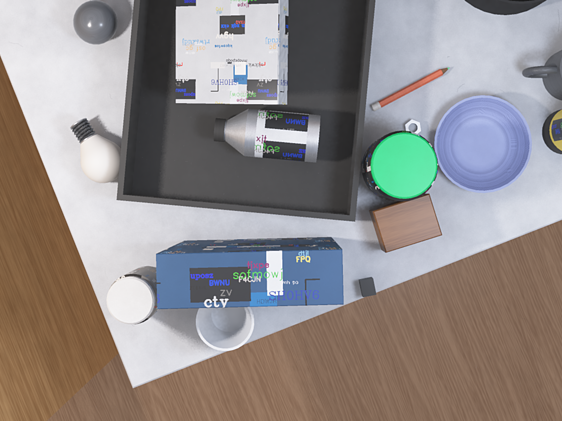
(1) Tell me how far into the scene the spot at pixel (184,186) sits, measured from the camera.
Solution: 135 cm.
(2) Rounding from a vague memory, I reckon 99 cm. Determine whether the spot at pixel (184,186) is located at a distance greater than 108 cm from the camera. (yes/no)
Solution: Yes.
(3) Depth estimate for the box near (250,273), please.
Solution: 107 cm.
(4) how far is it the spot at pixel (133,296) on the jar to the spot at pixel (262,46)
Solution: 33 cm.
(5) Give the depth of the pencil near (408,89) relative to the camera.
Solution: 134 cm.
